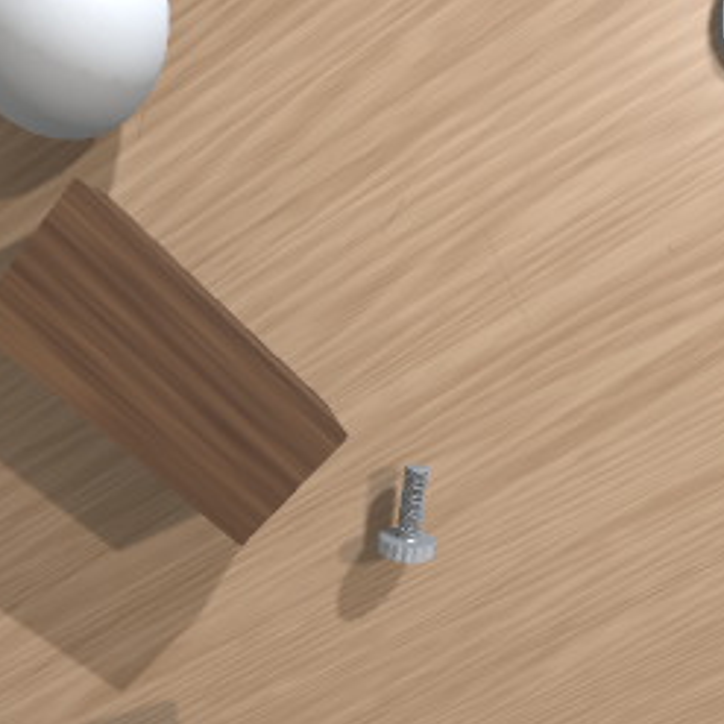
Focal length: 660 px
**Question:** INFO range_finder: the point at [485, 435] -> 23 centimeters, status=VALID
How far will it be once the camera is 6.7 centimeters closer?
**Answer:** 16.3 centimeters

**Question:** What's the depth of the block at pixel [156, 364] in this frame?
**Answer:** 16.3 centimeters

